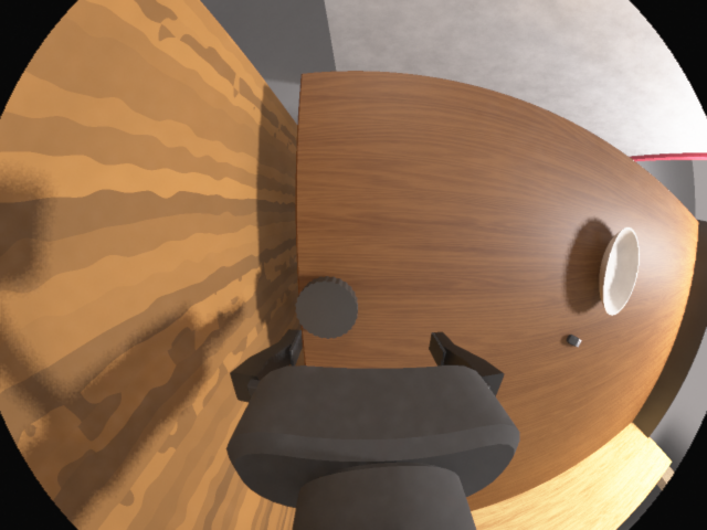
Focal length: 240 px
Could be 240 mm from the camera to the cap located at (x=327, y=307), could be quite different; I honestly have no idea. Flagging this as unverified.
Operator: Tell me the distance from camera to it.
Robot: 217 mm.
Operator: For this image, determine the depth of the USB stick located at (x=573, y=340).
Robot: 236 mm.
